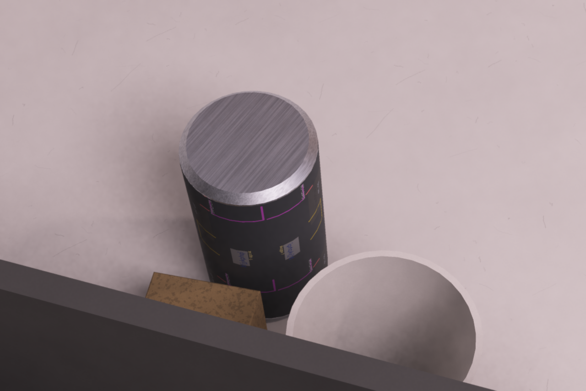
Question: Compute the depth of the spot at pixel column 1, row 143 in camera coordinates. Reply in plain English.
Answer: Relative to the camera, the spot at pixel column 1, row 143 sits at a depth of 72.4 cm.

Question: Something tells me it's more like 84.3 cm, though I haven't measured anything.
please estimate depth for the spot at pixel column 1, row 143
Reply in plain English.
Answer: The camera sees the spot at pixel column 1, row 143 at a depth of 72.4 cm.

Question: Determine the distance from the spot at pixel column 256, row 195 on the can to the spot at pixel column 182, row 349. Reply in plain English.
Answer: Taking depth into account, the spot at pixel column 256, row 195 on the can and the spot at pixel column 182, row 349 are 15.1 cm apart.

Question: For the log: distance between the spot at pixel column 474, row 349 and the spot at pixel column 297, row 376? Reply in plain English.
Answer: Between the spot at pixel column 474, row 349 and the spot at pixel column 297, row 376, the distance is 13.7 cm.

